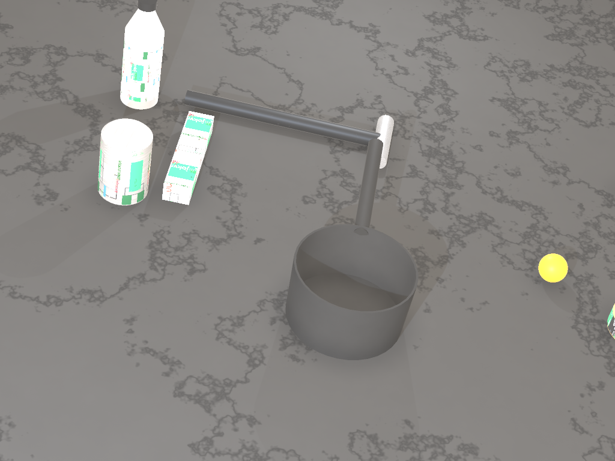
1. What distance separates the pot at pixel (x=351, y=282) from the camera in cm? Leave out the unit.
183
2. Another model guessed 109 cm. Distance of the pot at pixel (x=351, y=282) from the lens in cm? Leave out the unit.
183
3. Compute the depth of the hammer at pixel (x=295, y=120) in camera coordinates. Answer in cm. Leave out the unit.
206
